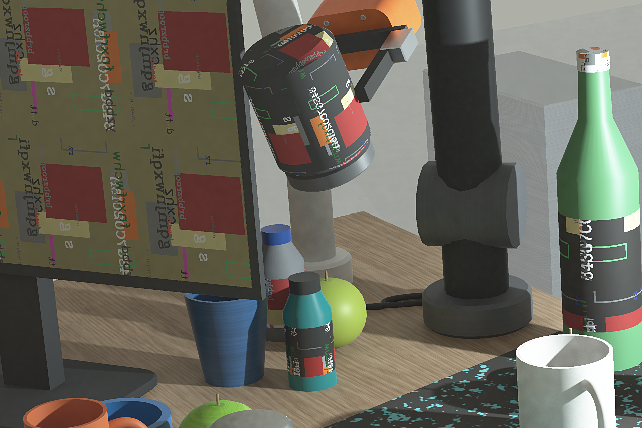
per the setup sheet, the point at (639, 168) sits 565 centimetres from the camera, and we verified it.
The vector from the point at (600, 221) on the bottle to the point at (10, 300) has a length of 79 centimetres.
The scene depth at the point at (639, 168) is 565 centimetres.
